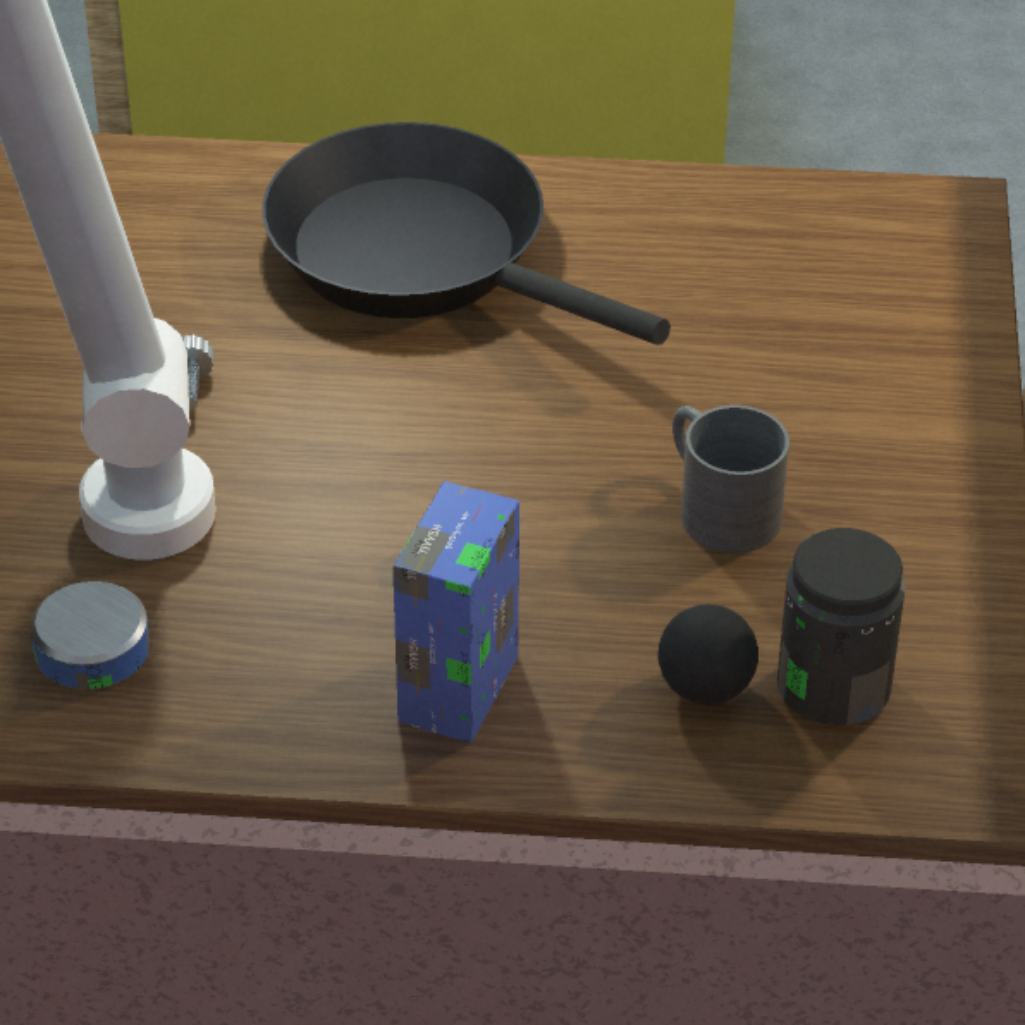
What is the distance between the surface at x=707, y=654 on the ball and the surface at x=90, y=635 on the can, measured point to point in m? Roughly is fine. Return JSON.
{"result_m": 0.4}

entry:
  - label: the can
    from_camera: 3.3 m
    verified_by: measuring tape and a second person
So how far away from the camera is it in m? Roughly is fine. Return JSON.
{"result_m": 3.3}

